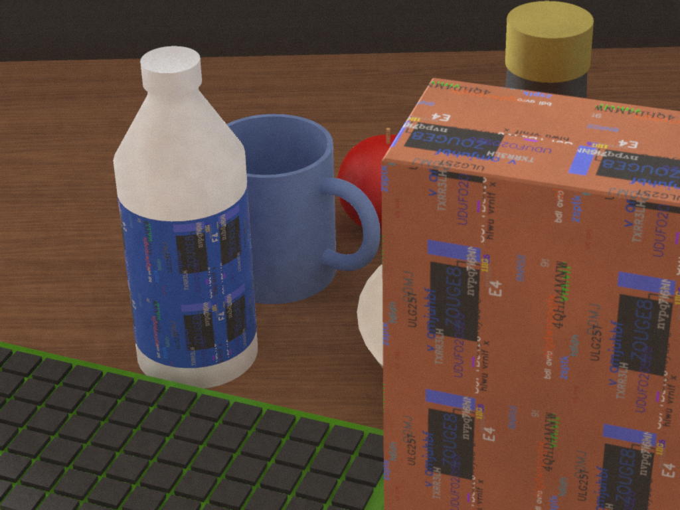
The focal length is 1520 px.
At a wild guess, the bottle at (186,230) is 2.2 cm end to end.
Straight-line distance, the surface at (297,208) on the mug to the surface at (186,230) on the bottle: 10.7 cm.
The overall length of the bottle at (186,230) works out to 19 cm.
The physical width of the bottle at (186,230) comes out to 6.7 cm.
